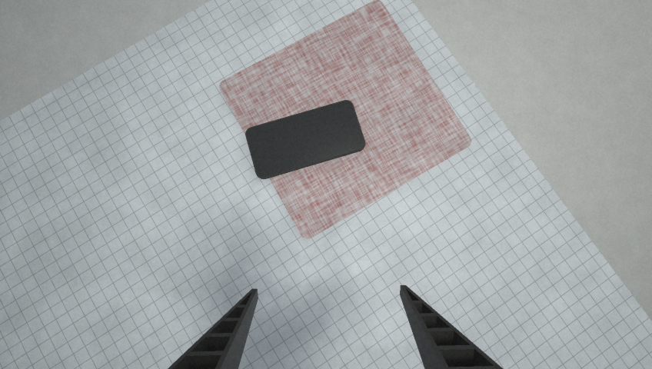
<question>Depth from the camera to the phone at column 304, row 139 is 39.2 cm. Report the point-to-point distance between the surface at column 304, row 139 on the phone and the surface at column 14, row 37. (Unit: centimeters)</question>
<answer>142.4 cm</answer>
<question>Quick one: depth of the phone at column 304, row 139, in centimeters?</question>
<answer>39.2 cm</answer>
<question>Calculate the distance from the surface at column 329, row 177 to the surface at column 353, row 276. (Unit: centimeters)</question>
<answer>13.7 cm</answer>
